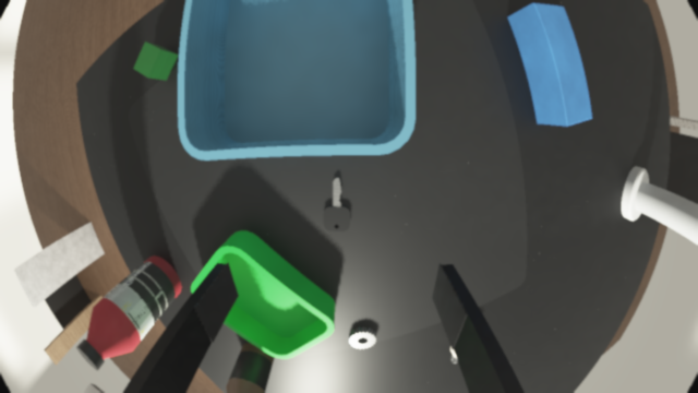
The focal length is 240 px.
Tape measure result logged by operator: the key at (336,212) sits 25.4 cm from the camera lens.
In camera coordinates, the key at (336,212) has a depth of 25.4 cm.
